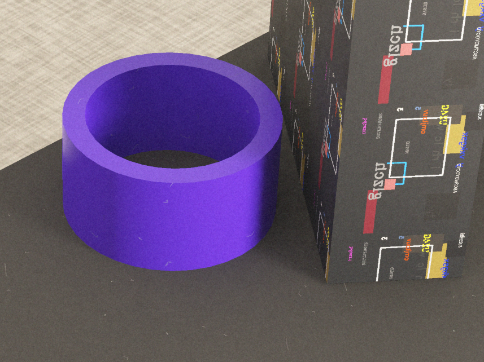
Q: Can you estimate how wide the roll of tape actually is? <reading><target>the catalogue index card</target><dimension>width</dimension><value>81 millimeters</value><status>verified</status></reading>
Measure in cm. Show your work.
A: Distance ≈ 86.4 cm
Edge pixels: (63, 154), (278, 168)
Apparent span = sqrt((278 - 63)^2 + (168 - 154)^2) = 215 px
Focal length ≈ 2010 px
Physical span = distance * apparent span / focal length = 86.4 * 215 / 2010 = 9.2 cm
